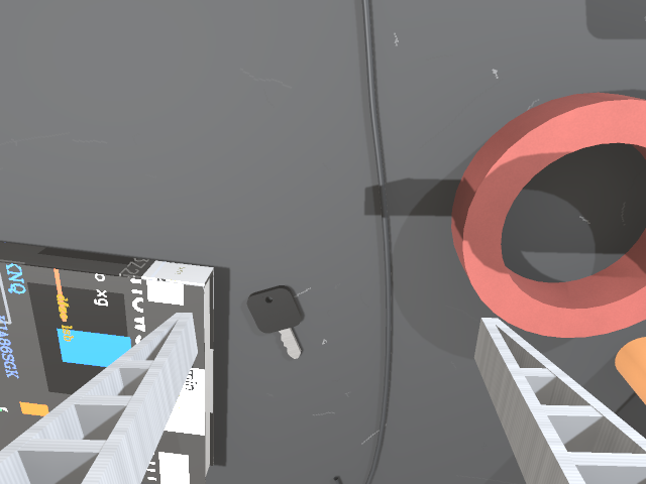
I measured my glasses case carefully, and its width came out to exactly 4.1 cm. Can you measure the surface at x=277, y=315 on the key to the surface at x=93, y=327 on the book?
Around 9.5 cm.

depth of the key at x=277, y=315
Around 23.9 cm.

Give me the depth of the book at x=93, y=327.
Around 23.1 cm.

